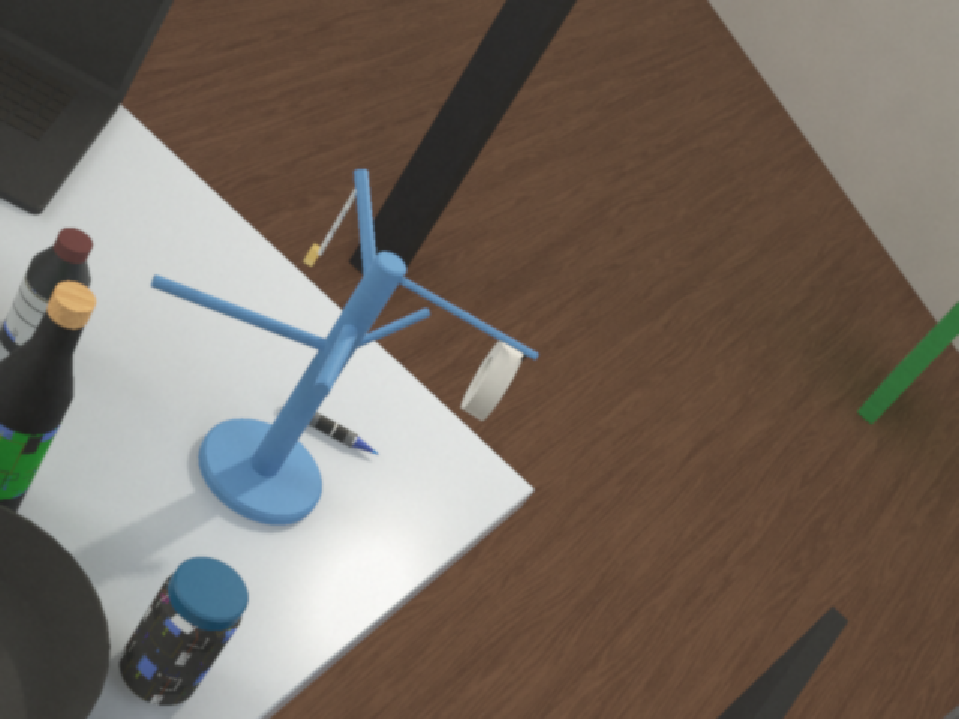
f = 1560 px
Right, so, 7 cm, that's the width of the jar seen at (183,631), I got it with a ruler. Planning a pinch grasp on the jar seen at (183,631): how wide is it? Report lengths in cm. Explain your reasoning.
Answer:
Physical size ≈ 7.0 cm (given)
Answer: 7.0 cm
